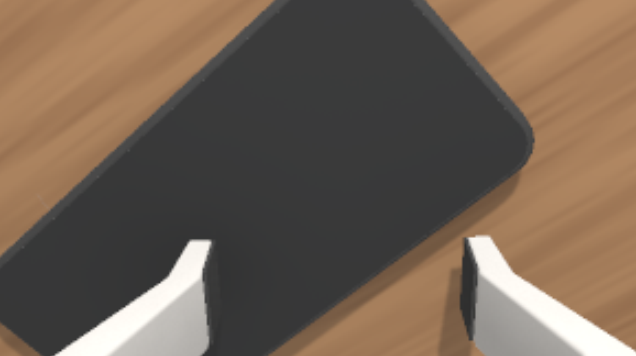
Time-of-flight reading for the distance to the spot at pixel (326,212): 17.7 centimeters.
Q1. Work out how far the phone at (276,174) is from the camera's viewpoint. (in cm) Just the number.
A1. 17.3

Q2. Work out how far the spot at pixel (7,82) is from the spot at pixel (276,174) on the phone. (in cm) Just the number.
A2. 7.3

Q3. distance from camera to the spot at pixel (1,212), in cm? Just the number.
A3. 19.2

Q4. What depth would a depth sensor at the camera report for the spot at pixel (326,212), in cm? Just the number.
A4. 17.7

